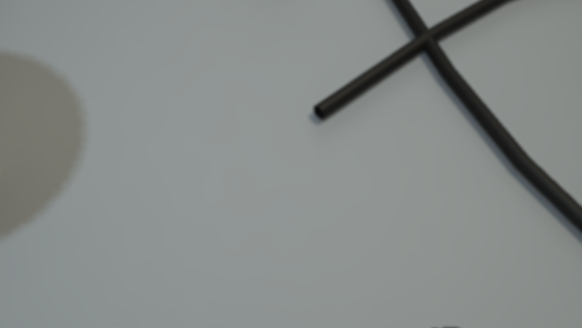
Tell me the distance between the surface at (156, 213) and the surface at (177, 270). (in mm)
They're about 24 millimetres apart.
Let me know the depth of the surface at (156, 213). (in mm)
It's roughly 222 millimetres from the lens.
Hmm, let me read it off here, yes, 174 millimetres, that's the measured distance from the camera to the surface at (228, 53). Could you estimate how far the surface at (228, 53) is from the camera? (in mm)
It's 174 millimetres away.
